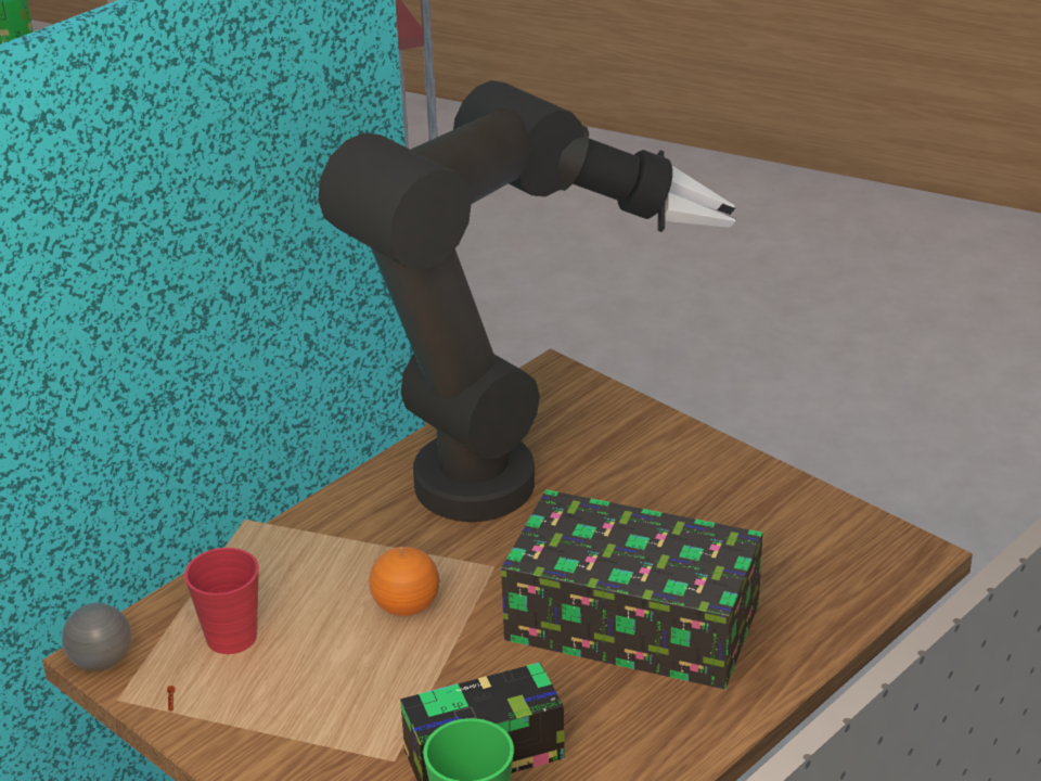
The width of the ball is 0.06m.
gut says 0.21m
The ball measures 0.06m across.
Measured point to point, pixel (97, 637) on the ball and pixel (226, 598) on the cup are 0.13m apart.
